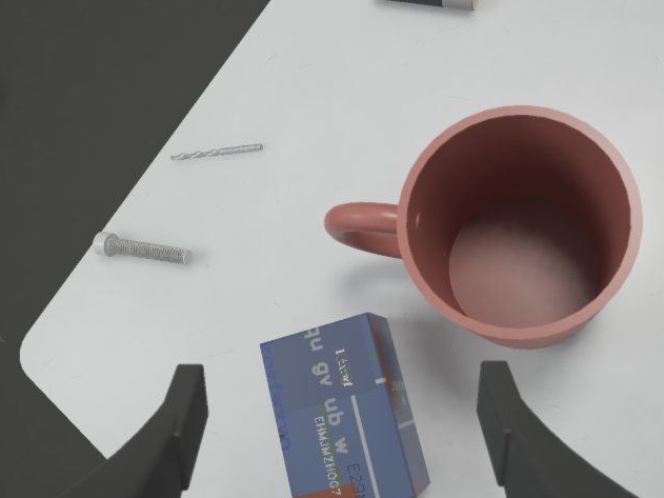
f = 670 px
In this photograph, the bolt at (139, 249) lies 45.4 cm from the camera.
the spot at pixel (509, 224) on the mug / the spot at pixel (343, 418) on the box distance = 14.7 cm.
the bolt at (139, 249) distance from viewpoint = 45.4 cm.
